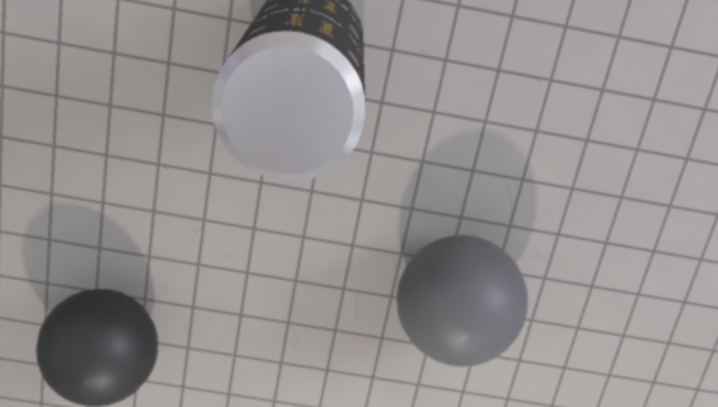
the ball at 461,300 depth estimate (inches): 15.5
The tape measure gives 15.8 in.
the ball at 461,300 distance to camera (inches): 15.8
